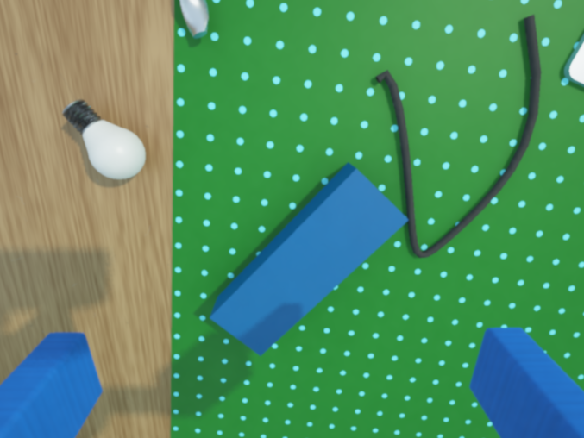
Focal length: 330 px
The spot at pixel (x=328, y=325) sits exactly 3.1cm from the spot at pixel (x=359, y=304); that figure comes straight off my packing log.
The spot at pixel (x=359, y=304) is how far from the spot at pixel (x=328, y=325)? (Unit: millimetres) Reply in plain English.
A string stretched from the spot at pixel (x=328, y=325) to the spot at pixel (x=359, y=304) would measure 31 mm.

